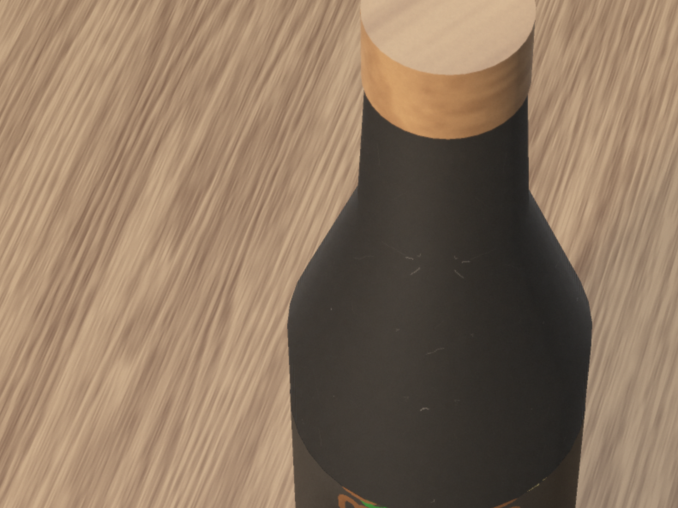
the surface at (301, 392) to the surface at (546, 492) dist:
5.5 cm.
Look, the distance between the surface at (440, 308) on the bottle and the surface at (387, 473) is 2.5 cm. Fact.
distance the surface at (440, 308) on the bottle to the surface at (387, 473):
2.5 cm.
